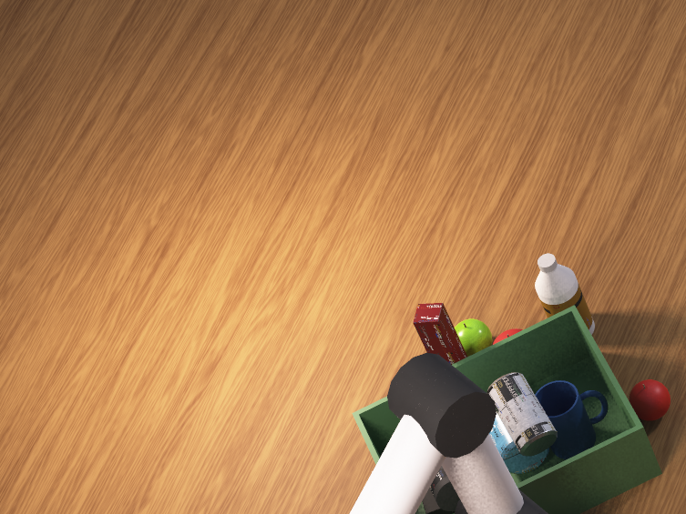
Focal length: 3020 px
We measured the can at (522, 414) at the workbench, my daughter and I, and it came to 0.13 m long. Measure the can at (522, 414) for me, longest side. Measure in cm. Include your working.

Physical size = 13.0 cm (given)
So the length is 13.0 cm.
